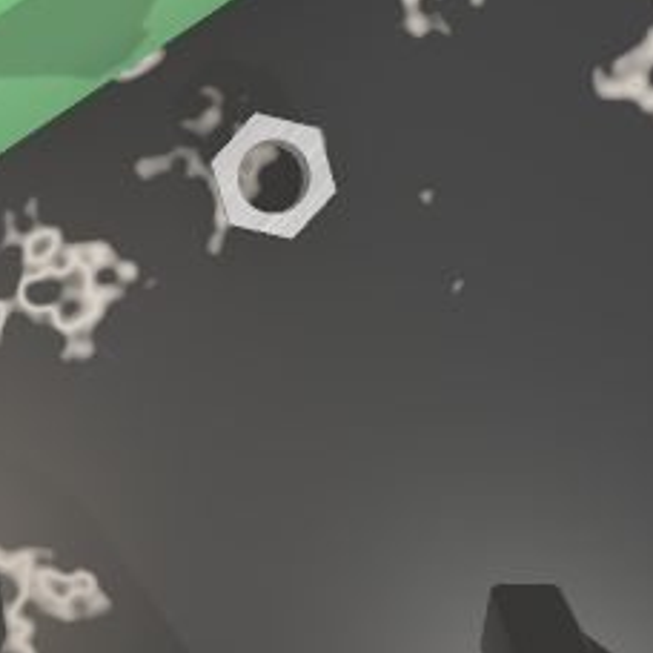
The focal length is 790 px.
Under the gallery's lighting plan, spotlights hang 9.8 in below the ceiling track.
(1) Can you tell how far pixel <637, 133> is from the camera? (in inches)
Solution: 8.2 in
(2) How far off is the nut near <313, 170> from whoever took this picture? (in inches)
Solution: 7.2 in
